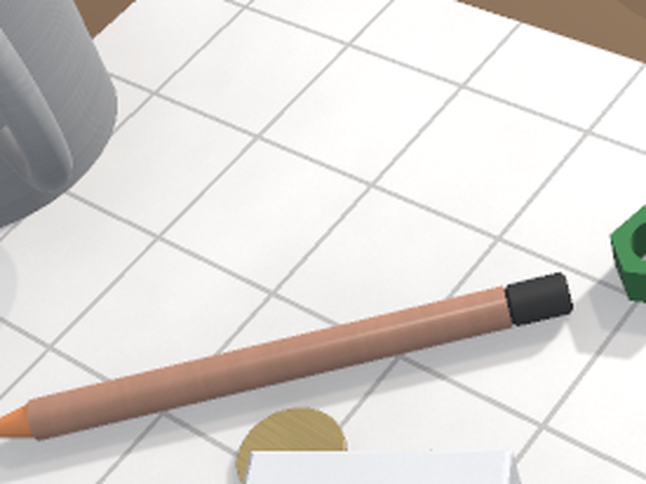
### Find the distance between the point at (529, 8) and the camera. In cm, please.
About 40.1 cm.

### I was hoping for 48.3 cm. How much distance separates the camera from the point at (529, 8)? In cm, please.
About 40.1 cm.

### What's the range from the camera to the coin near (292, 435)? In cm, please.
About 32.3 cm.

